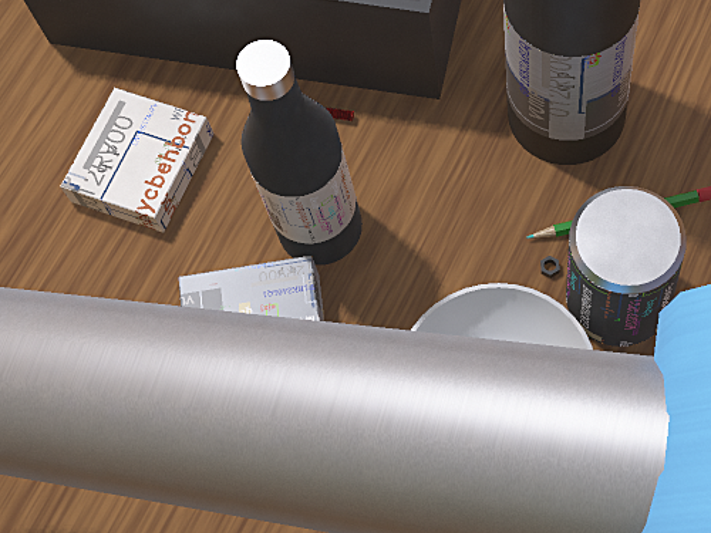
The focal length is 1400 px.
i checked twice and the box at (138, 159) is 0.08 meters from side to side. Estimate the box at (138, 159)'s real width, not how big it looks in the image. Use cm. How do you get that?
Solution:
Physical span: about 8.0 cm (from the question)
No estimate is needed, so the answer is 8.0 cm.
